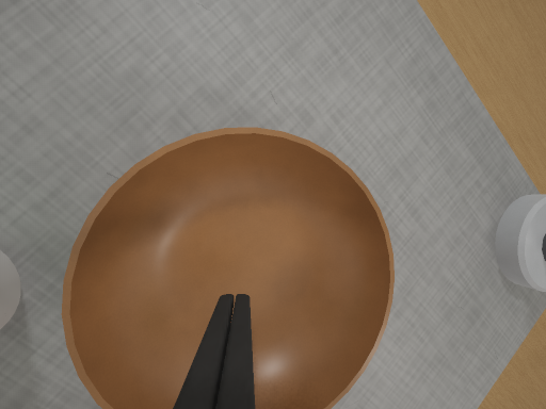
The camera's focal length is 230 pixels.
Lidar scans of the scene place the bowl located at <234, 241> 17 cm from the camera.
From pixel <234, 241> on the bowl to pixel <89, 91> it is 13.4 cm.
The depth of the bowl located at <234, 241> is 17 cm.
